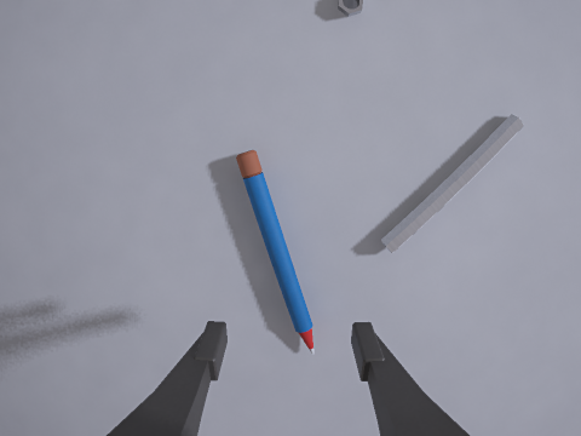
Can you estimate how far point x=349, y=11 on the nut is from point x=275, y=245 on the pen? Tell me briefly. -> Around 10.1cm.
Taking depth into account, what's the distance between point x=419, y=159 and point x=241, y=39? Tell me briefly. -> My estimate is 9cm.
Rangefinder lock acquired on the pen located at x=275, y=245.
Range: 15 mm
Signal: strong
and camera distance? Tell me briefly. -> It looks closer to 15.1cm, so I'd double-check that 15 mm.
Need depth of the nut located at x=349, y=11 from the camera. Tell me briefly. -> That's 12.8cm.
